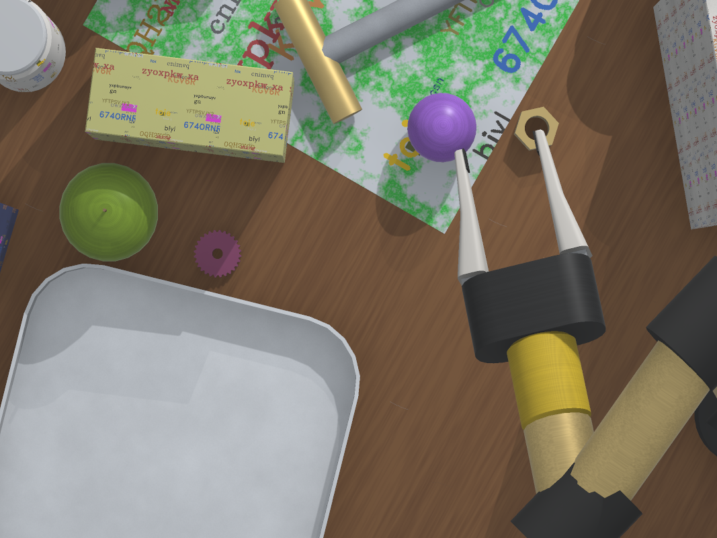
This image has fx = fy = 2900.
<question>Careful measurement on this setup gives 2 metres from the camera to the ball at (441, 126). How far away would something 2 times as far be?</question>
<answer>4 metres</answer>
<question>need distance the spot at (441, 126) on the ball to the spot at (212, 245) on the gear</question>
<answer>roughly 0.18 metres</answer>
